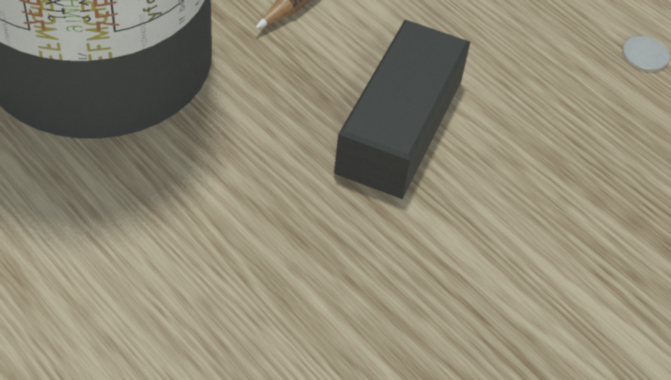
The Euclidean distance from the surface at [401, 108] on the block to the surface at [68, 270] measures 0.13 meters.
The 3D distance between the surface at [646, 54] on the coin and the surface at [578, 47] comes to 0.03 meters.
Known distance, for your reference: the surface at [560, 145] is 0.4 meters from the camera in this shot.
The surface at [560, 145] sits 0.4 meters from the camera.
